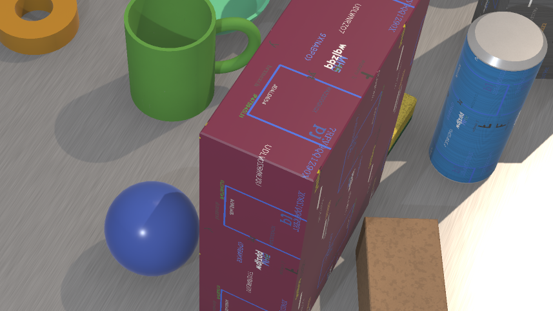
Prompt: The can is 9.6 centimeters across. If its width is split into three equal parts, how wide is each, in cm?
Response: 3.2

